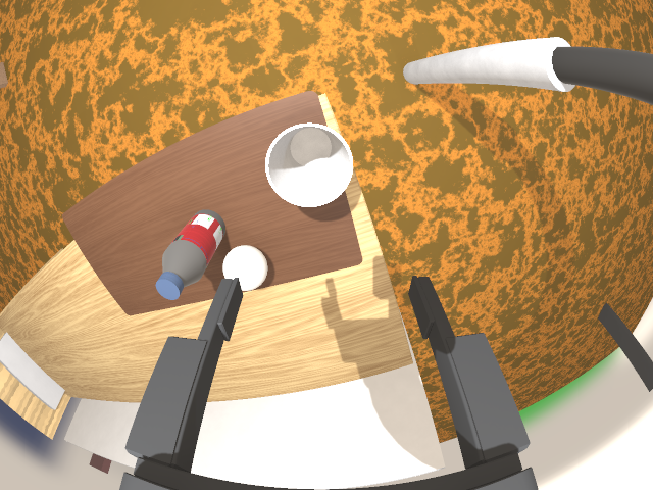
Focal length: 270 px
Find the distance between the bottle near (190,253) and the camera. 285 millimetres
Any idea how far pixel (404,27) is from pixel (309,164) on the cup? 880 millimetres
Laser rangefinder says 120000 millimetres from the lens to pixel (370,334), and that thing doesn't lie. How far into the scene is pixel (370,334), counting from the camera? It looks closer to 525 millimetres, so I'd double-check that 120000 millimetres.
